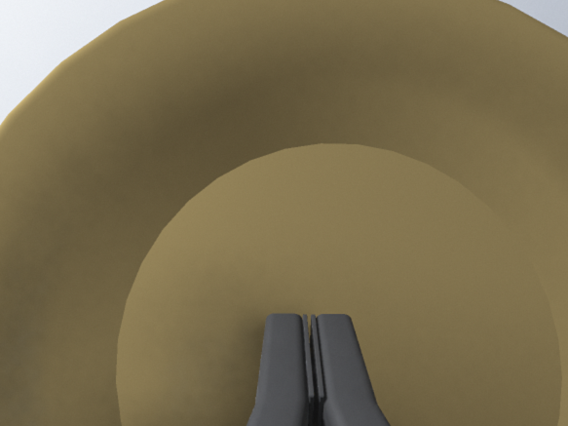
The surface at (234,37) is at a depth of 6.8 in.
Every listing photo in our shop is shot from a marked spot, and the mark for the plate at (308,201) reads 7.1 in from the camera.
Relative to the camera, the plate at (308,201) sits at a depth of 7.1 in.
